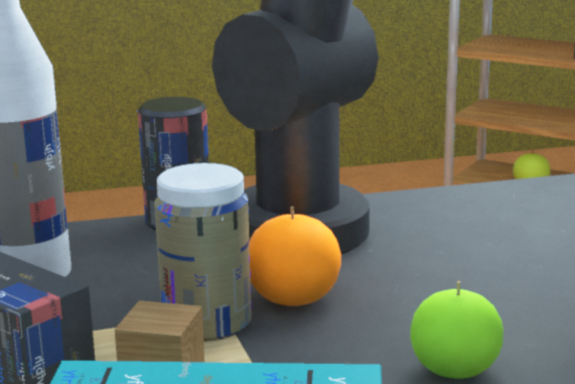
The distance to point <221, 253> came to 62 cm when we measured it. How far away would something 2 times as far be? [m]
1.24 meters.
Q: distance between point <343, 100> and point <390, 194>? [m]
0.139 meters.
